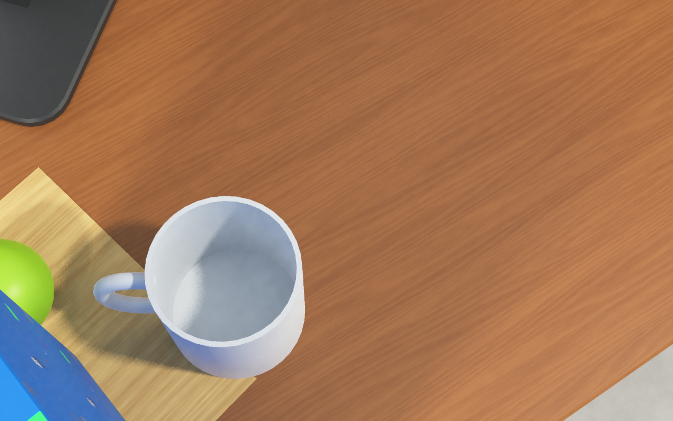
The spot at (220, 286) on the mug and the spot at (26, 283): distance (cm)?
12.1cm
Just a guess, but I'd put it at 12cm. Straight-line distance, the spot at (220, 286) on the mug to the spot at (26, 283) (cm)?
12.1cm
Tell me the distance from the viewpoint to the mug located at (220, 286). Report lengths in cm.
64.3cm
